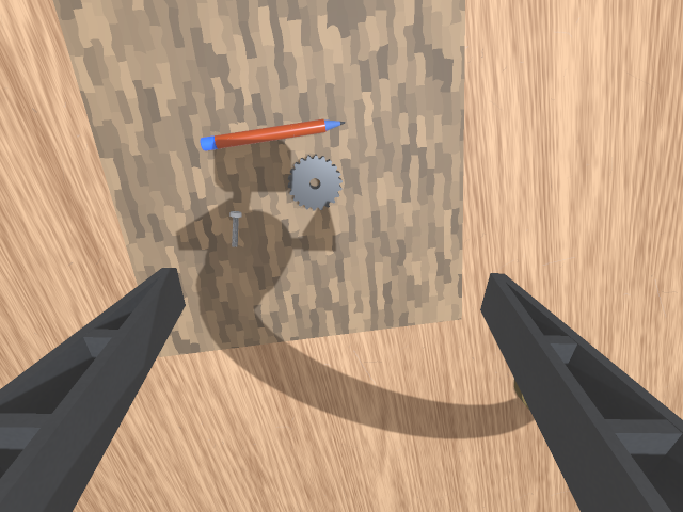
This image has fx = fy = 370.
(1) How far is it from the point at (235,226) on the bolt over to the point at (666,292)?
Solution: 20 inches
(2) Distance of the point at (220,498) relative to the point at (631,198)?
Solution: 24.4 inches
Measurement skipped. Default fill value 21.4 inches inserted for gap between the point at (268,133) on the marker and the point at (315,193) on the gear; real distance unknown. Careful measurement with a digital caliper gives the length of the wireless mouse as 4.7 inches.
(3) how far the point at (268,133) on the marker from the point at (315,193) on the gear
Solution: 2.7 inches
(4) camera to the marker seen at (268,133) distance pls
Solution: 13.3 inches
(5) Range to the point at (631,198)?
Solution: 15.8 inches
